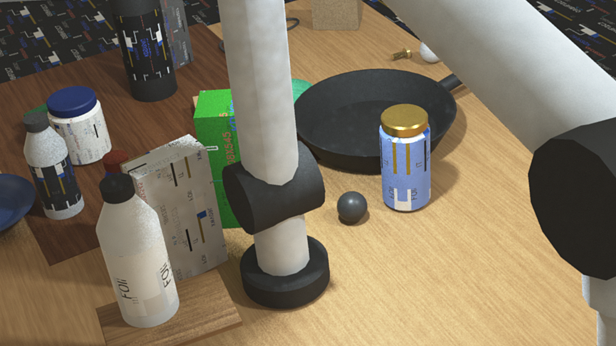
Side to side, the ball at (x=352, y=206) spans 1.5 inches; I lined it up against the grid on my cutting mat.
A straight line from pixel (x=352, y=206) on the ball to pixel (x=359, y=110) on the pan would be 10.7 inches long.
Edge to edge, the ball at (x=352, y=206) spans 1.5 inches.
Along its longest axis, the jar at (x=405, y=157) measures 5.4 inches.
